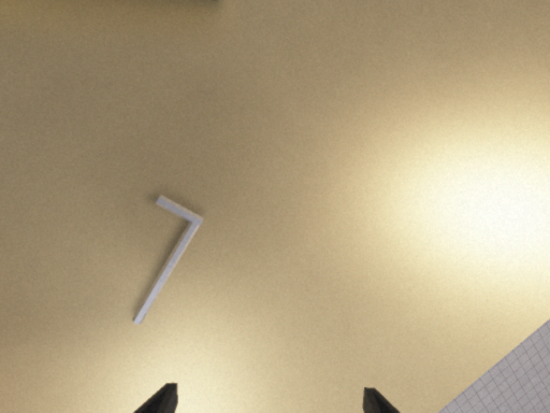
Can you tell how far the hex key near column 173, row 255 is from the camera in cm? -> about 15.9 cm
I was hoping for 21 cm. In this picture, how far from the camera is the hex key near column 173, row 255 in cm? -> about 15.9 cm
